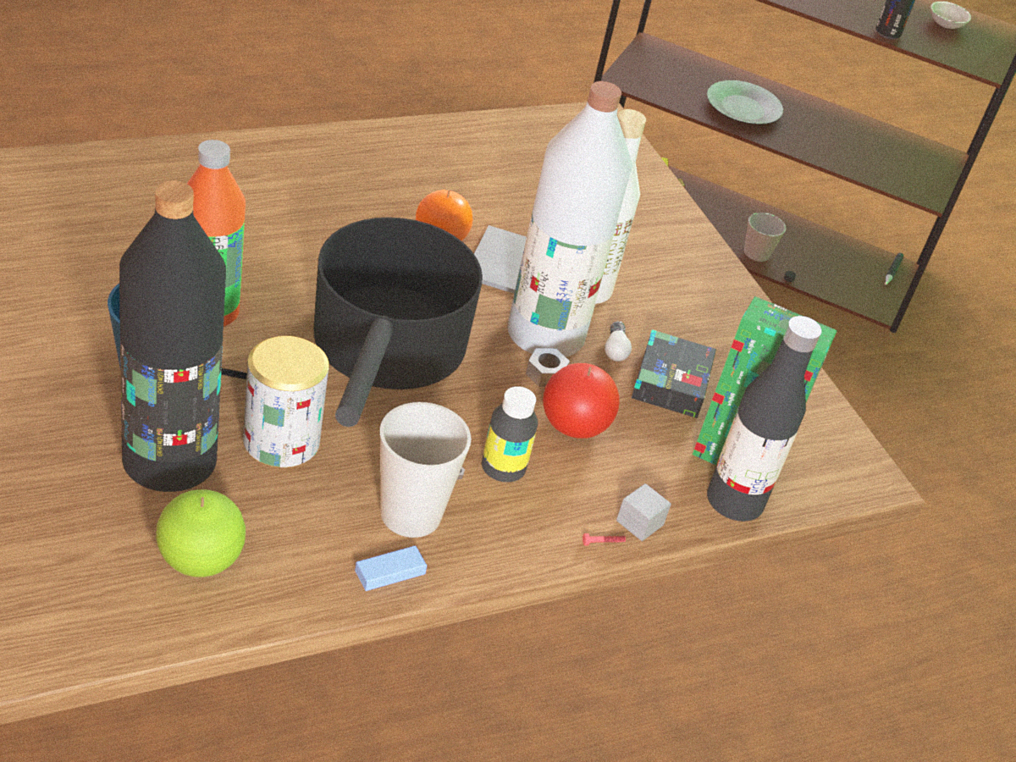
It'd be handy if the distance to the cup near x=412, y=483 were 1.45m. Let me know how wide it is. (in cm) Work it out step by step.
Distance from the camera ≈ 131.0 cm
Edges: (380, 469), (460, 469)
Apparent span = 460 − 380 = 80 px
Focal length ≈ 1460 px
True span = distance from the camera × apparent span ÷ focal length = 131.0 × 80 ÷ 1460 = 7.2 cm
